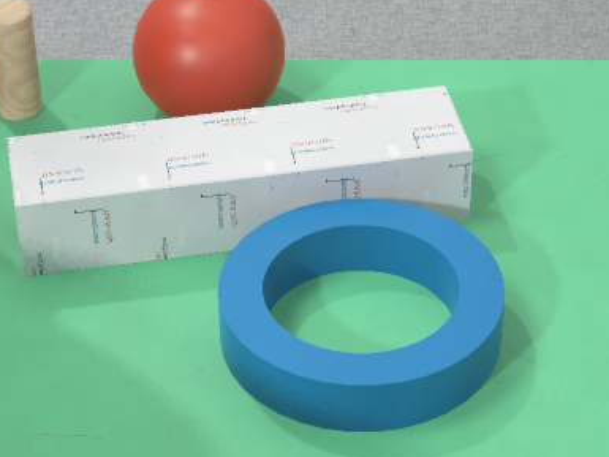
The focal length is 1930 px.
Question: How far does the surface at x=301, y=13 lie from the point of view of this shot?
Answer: Around 227.1 cm

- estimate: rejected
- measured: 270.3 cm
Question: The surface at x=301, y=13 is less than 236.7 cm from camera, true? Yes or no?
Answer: No

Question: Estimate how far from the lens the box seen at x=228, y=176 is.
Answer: Around 92.7 cm

